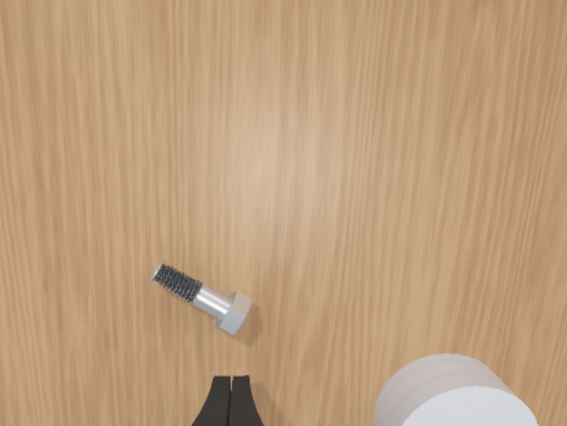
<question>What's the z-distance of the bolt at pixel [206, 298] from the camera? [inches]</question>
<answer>The camera is 6.6in from the bolt at pixel [206, 298].</answer>
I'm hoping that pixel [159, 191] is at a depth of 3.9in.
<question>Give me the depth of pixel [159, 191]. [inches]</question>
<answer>Somewhere near 6.7in.</answer>
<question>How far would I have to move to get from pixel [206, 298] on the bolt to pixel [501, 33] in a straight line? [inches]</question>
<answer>It comes to 5.6in.</answer>
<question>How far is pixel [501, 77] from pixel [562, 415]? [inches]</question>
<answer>Roughly 6in.</answer>
